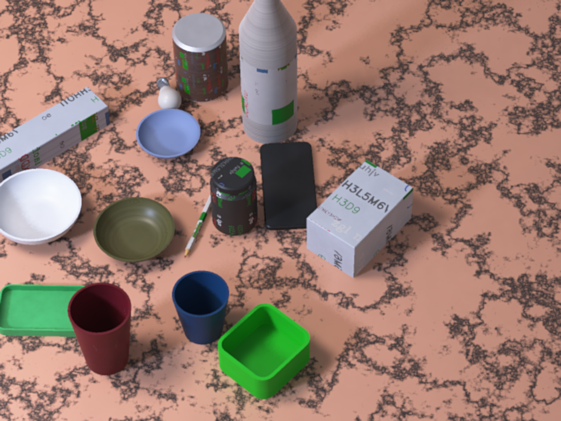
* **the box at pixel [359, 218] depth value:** 7.3 feet.
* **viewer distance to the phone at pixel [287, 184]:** 7.6 feet.
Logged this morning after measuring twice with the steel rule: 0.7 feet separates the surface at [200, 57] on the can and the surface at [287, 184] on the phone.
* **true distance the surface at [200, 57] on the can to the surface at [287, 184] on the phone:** 0.7 feet.
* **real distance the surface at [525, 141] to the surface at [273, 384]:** 1.8 feet.
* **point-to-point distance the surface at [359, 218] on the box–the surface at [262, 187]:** 0.6 feet.
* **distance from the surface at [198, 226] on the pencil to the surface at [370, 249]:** 0.8 feet.
